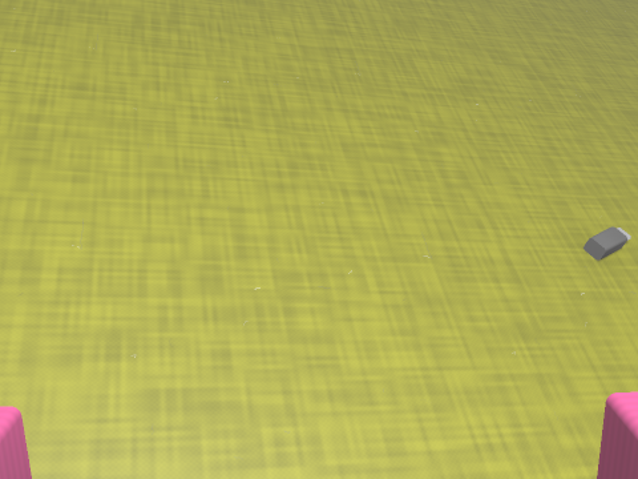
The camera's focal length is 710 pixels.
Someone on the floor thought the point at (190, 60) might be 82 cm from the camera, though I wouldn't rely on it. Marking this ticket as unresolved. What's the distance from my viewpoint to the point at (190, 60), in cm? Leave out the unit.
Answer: 41
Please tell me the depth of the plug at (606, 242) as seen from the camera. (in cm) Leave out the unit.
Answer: 35
